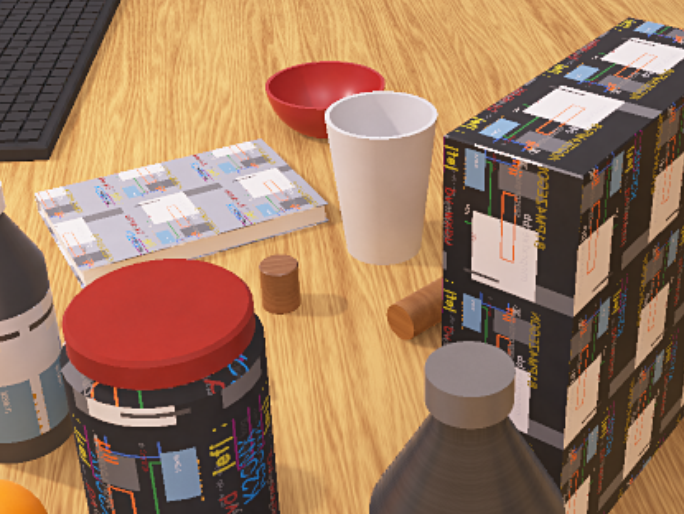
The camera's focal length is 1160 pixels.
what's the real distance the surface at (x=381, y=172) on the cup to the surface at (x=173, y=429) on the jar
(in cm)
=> 31.9 cm
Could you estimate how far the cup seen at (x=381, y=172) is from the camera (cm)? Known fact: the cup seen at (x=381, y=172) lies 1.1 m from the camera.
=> 110 cm
